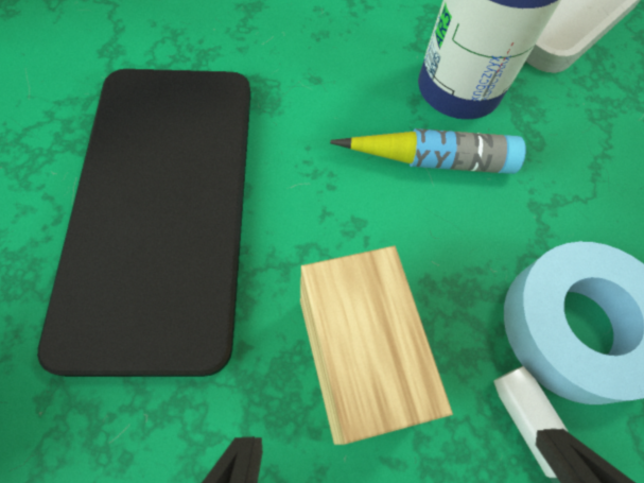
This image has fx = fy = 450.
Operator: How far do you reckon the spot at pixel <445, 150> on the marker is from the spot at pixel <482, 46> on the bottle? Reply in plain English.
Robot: The Euclidean distance from the spot at pixel <445, 150> on the marker to the spot at pixel <482, 46> on the bottle measures 4.7 centimeters.
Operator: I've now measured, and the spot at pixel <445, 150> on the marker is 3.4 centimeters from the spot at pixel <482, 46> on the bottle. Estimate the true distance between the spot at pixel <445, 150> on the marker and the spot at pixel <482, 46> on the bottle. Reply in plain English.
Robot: Straight-line distance, the spot at pixel <445, 150> on the marker to the spot at pixel <482, 46> on the bottle: 3.4 centimeters.
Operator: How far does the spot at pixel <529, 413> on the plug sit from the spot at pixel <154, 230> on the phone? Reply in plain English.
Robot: A straight line from the spot at pixel <154, 230> on the phone to the spot at pixel <529, 413> on the plug would be 12.3 centimeters long.
